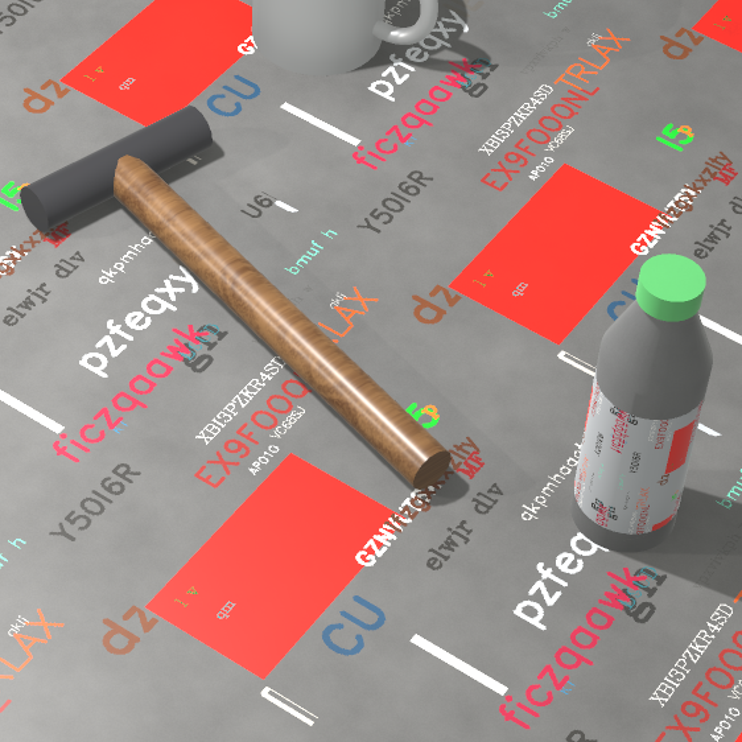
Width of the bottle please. 2 inches
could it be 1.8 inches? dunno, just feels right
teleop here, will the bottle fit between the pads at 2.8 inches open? Yes
